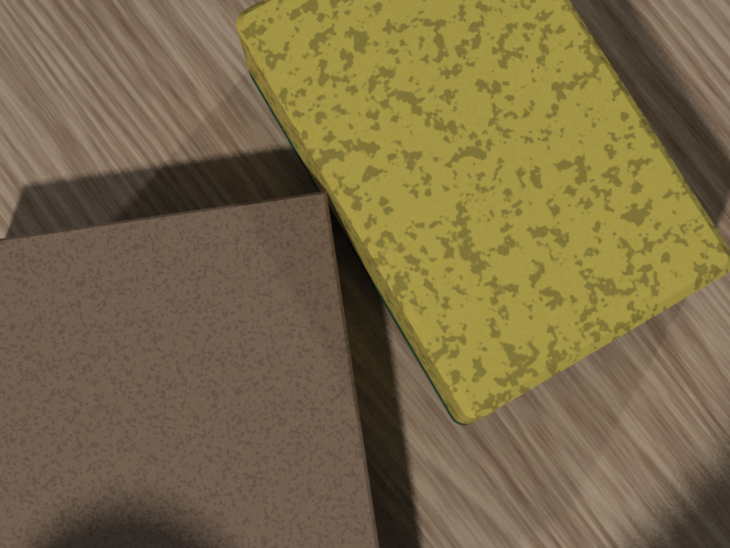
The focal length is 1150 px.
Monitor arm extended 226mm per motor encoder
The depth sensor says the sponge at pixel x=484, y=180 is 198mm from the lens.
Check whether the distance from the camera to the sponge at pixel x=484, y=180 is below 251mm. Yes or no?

yes

